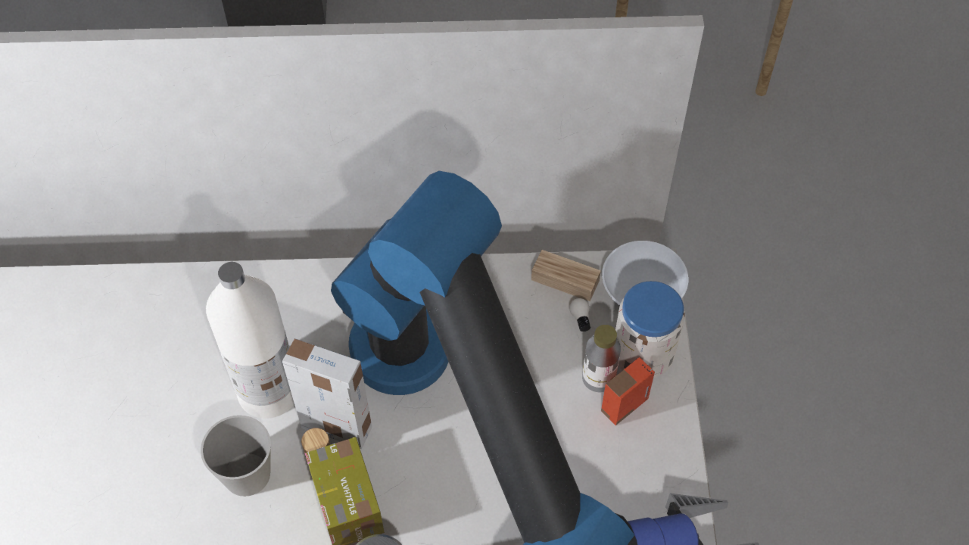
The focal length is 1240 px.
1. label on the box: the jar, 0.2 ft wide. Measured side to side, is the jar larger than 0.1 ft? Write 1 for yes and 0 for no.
1
